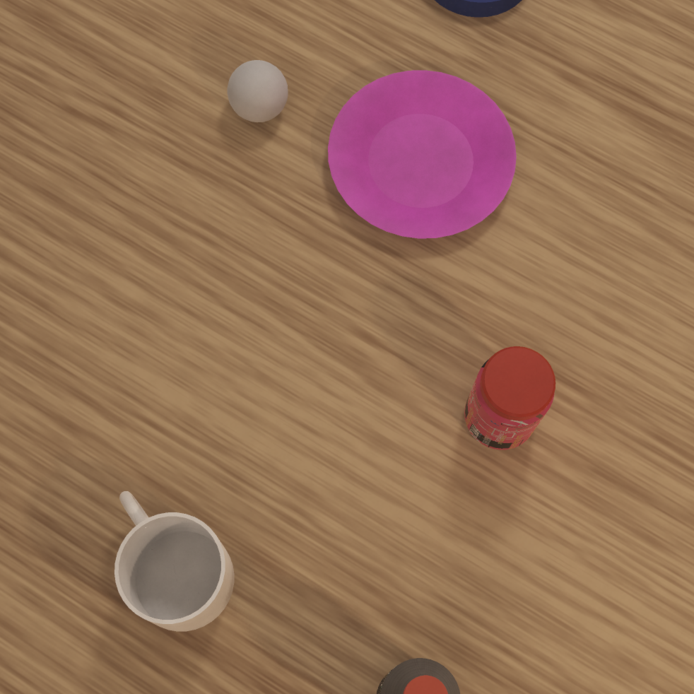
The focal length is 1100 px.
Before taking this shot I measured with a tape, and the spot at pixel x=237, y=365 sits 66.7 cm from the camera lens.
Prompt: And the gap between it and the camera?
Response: No need to estimate: it's 66.7 cm.

